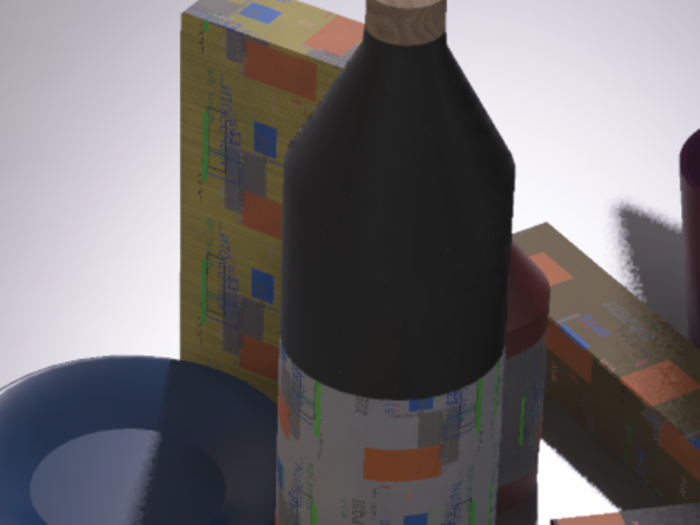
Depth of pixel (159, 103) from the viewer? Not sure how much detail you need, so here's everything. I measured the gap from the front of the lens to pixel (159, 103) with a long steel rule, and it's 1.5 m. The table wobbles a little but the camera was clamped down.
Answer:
1.5 m
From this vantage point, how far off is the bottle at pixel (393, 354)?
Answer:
approx. 1.1 m
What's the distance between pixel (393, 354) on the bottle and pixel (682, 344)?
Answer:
approx. 0.2 m
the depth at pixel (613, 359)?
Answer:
approx. 1.3 m
